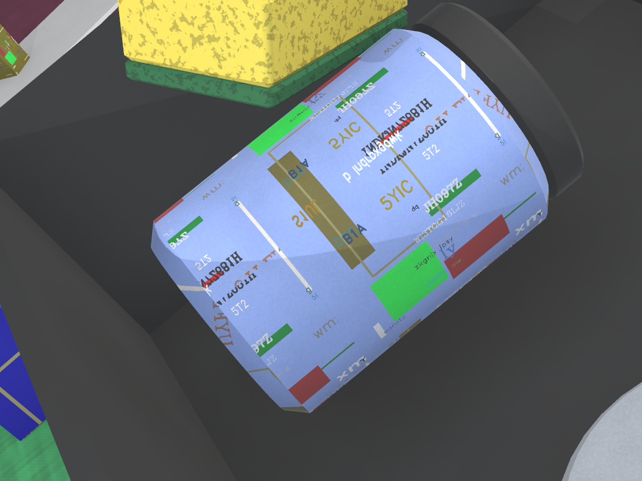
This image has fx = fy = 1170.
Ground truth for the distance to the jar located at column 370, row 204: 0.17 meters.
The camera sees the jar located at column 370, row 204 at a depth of 0.17 meters.
